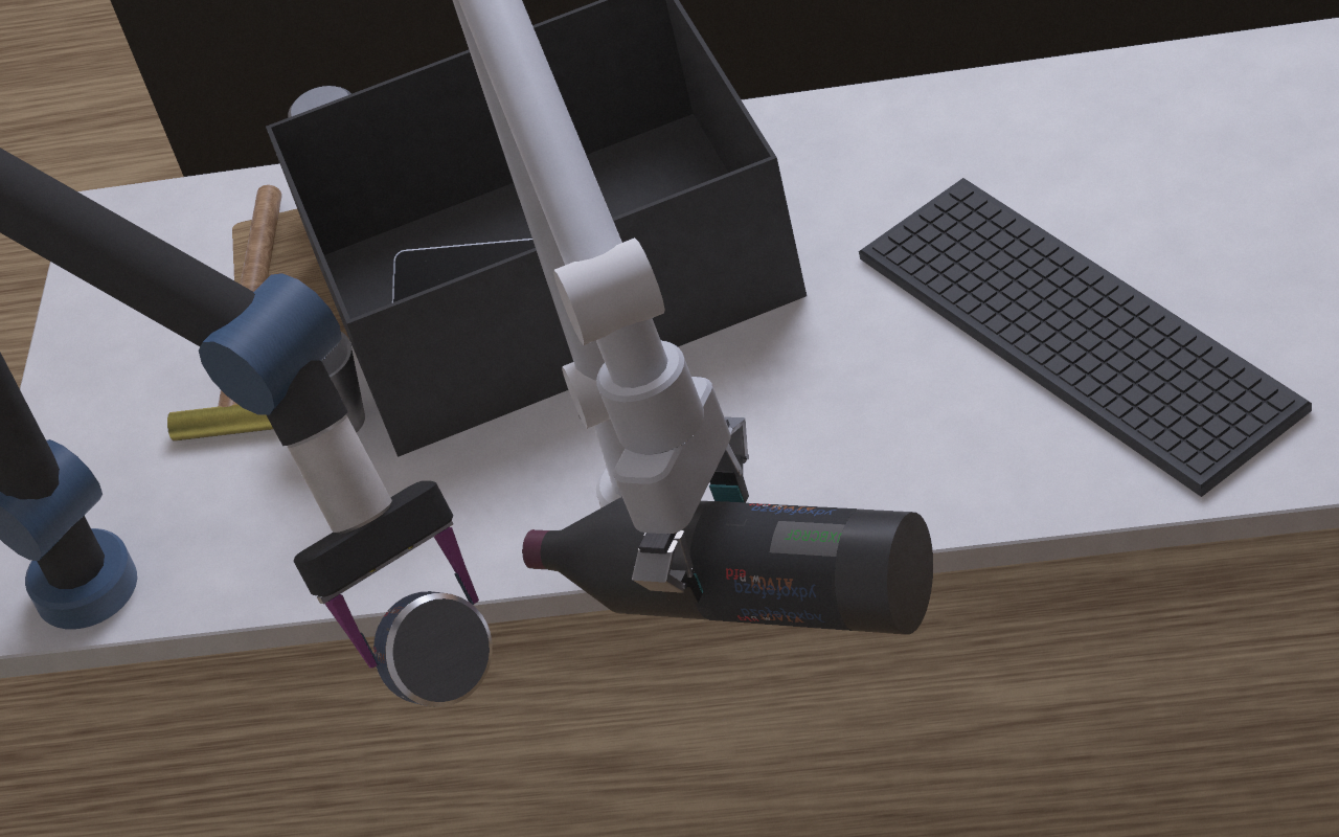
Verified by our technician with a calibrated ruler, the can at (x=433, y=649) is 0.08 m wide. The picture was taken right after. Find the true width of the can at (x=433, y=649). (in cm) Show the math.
Real size ≈ 8.0 cm (as stated)
No estimate is needed, so the answer is 8.0 cm.
